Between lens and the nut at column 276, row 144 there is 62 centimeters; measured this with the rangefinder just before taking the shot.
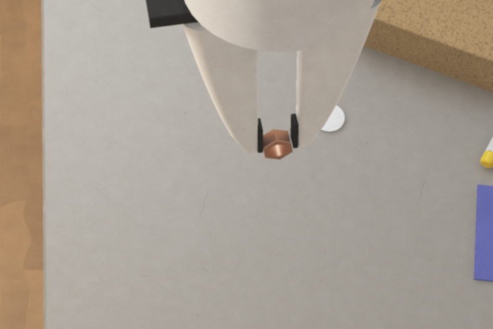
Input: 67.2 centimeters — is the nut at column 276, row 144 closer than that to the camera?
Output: Yes
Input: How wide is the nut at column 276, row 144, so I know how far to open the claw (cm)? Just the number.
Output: 1.2
